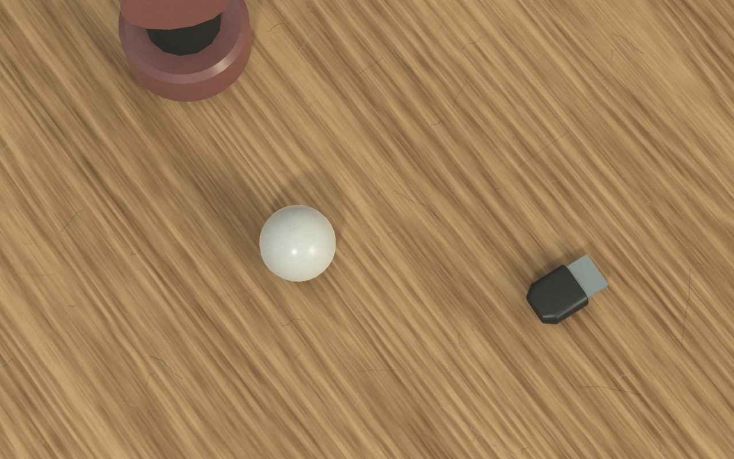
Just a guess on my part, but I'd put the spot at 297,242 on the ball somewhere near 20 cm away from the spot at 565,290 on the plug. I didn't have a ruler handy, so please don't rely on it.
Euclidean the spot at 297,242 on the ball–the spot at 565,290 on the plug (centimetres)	15
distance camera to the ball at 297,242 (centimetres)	100
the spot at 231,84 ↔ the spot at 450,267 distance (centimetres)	17
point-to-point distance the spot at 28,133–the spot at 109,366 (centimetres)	15
